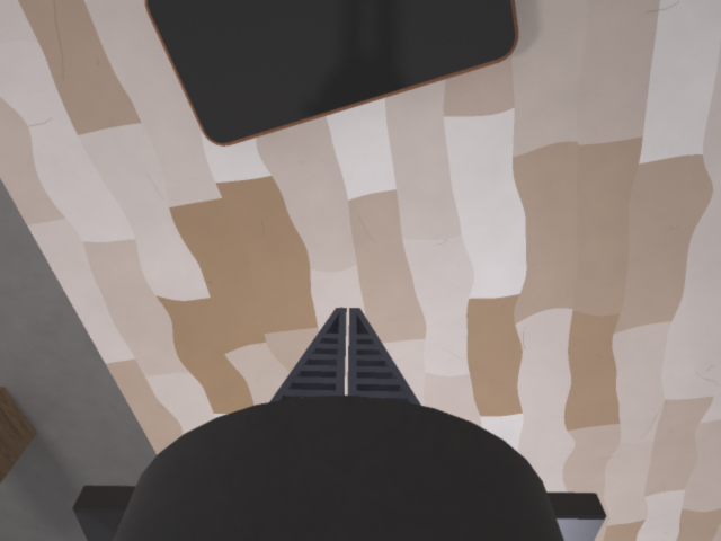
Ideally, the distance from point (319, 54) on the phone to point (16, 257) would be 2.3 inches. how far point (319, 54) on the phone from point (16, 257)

46 inches

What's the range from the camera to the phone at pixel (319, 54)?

9 inches

